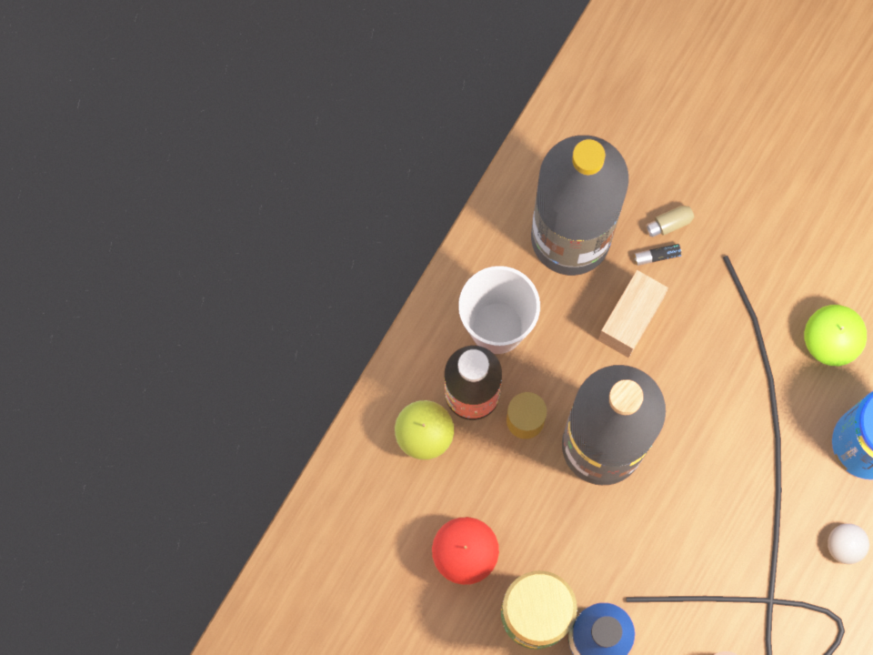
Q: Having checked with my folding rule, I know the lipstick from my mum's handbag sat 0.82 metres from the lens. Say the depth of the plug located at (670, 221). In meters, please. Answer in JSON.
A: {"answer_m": 2.14}
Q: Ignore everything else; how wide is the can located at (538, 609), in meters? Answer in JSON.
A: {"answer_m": 0.08}
